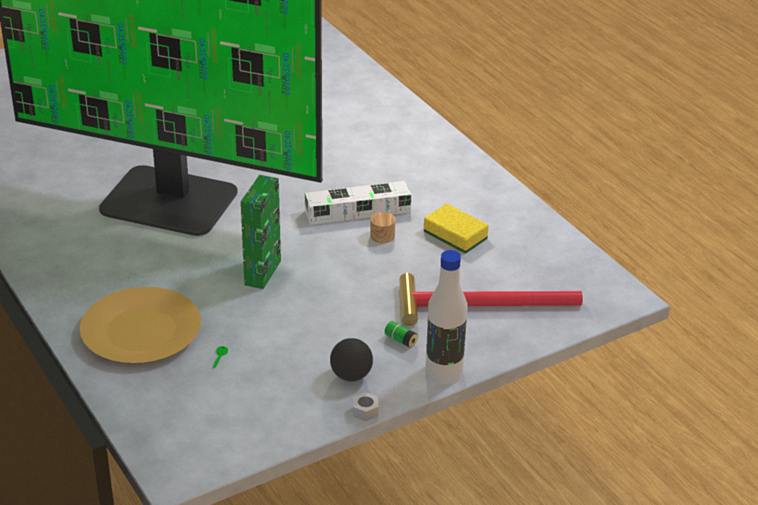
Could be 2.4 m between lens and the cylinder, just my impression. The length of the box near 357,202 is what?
0.2 m, roughly.
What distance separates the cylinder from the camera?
Roughly 2.59 m.
